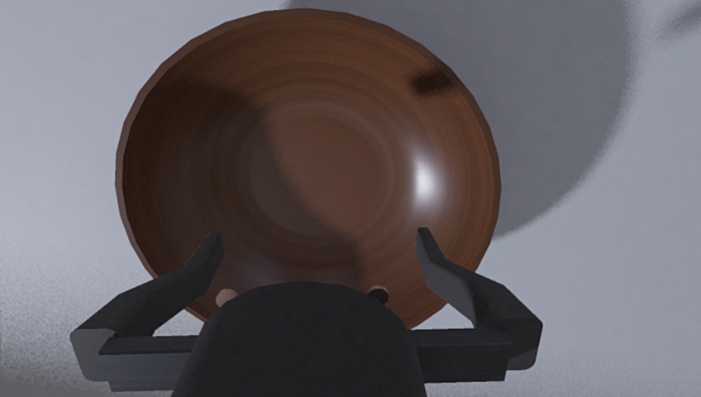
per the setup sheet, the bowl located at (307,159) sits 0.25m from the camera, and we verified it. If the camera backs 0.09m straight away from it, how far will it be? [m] 0.34
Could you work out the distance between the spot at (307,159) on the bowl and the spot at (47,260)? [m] 0.199
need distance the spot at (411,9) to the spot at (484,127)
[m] 0.078
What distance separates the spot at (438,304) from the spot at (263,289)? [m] 0.167
